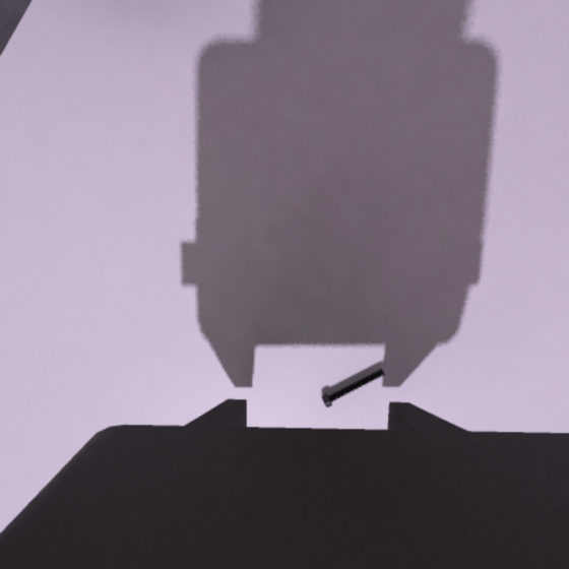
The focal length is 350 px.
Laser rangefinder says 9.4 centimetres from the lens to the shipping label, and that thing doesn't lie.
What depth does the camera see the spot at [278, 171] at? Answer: 11.8 centimetres
